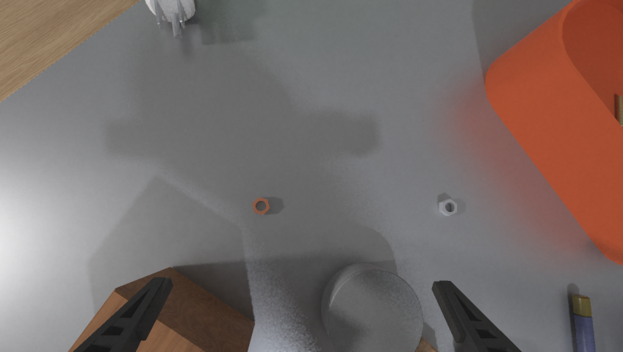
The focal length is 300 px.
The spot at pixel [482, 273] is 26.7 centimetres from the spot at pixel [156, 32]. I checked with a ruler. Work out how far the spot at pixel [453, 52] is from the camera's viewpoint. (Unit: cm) The depth is 21.7 cm.
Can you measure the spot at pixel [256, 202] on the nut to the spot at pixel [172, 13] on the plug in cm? Straight line: 13.1 cm.
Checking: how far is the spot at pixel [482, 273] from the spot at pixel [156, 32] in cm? It comes to 26.7 cm.
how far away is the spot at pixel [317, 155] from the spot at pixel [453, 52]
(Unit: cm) Straight line: 12.8 cm.
